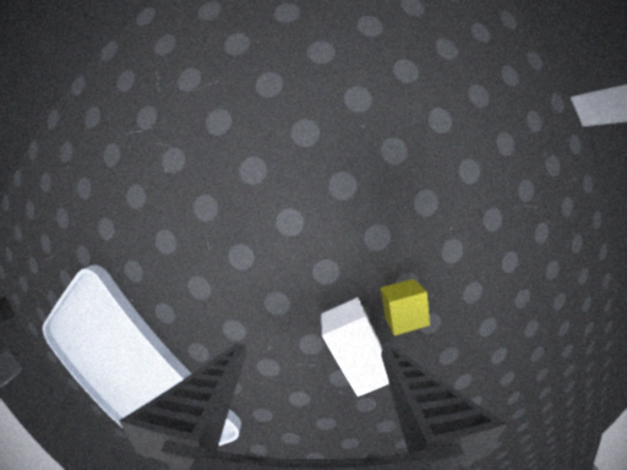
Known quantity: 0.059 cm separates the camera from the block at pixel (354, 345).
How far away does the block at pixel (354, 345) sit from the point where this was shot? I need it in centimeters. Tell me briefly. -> It looks closer to 17.2 cm, so I'd double-check that 0.059 cm.
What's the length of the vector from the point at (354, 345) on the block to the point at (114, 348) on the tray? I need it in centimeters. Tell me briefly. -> I get 21.9 cm.
